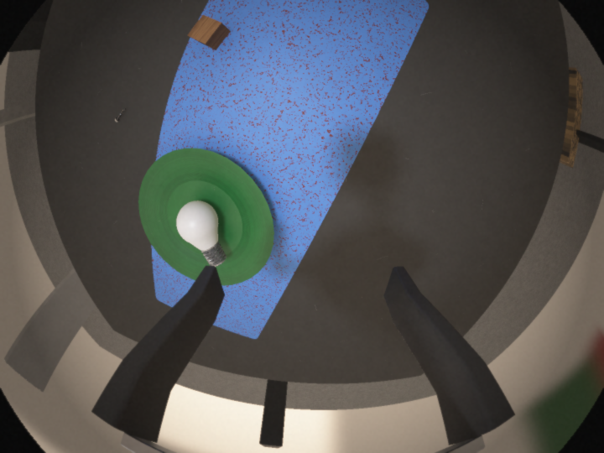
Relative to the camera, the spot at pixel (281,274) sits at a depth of 29.7 centimetres.
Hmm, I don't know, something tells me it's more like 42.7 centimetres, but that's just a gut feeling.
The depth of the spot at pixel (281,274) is 29.7 centimetres.
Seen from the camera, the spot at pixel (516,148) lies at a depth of 18.3 centimetres.
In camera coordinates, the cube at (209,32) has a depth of 12.9 centimetres.
